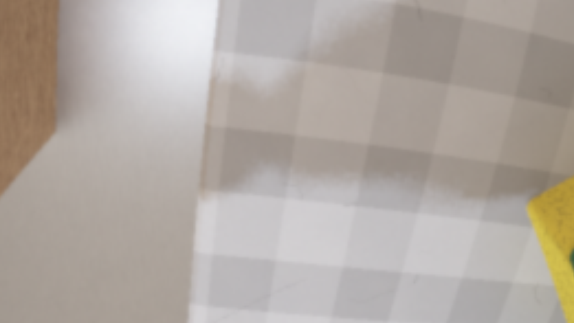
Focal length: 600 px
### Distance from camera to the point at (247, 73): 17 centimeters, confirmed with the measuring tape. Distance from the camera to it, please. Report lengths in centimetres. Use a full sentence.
Relative to the camera, the point at (247, 73) sits at a depth of 17 centimeters.

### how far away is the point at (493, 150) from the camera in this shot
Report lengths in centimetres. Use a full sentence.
Seen from the camera, the point at (493, 150) lies at a depth of 18.3 centimeters.

